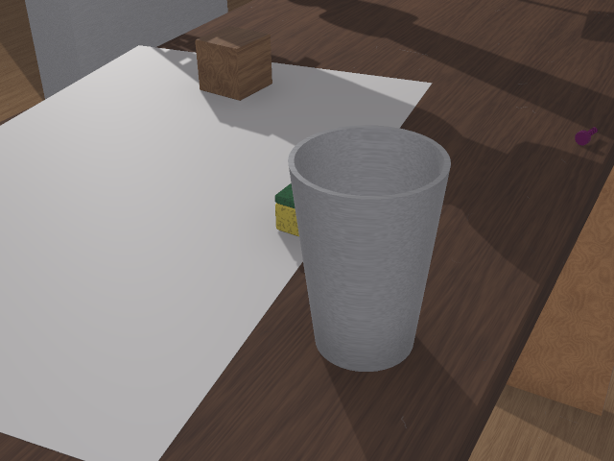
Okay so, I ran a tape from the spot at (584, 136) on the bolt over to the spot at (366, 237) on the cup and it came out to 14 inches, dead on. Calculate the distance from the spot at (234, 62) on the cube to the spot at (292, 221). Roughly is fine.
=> 10 inches.
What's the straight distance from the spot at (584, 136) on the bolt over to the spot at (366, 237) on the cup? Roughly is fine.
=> 14 inches.
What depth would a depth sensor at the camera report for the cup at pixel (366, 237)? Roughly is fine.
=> 15 inches.
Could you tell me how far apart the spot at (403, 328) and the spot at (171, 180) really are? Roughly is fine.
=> 11 inches.
